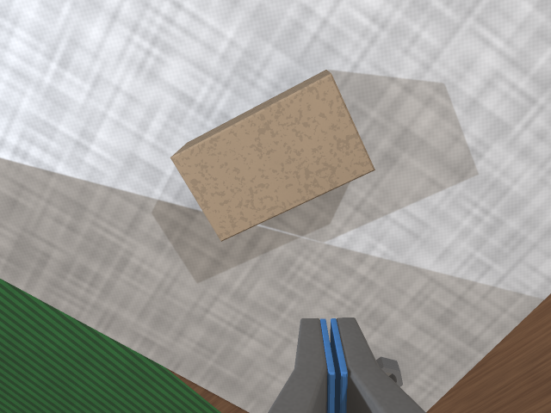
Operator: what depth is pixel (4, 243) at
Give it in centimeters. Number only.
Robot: 26.8
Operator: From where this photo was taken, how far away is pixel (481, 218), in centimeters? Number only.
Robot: 24.9
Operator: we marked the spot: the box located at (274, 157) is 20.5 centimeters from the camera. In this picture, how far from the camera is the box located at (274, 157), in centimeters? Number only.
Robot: 20.5
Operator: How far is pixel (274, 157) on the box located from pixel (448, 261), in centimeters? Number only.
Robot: 13
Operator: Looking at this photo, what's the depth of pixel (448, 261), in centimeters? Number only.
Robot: 25.9
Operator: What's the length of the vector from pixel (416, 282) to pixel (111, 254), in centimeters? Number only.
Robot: 18.8
